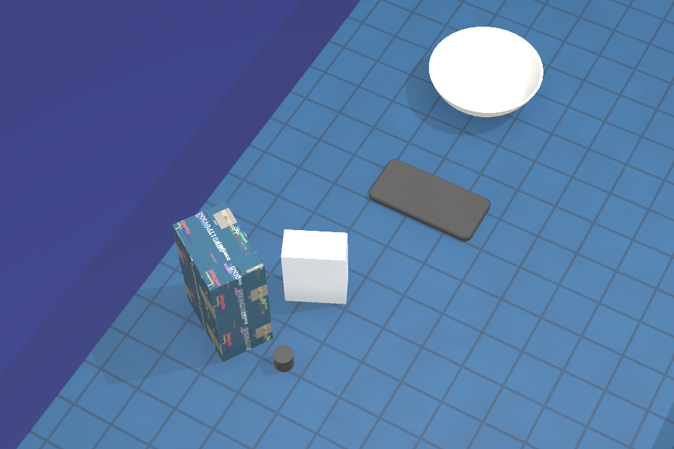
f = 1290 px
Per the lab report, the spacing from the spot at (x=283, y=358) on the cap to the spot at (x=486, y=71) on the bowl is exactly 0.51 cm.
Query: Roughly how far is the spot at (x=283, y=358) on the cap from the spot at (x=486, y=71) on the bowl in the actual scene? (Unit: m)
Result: It looks closer to 0.51m, so I'd double-check that 0.51 cm.
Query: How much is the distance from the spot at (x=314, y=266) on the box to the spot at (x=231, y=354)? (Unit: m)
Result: 0.14m.
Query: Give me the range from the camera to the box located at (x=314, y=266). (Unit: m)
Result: 1.45m.
